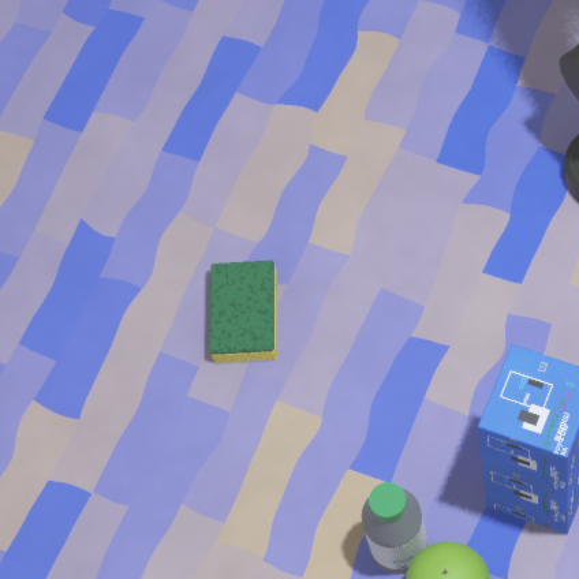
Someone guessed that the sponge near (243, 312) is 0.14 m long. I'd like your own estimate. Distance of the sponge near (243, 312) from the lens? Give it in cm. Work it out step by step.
Actual span ≈ 9.3 cm
Edges: (243, 262), (243, 361)
Apparent span = 361 - 262 = 99 px
Focal length ≈ 1930 px
Depth = focal length * actual span / apparent span = 1930 * 9.3 / 99 = 181.3 cm
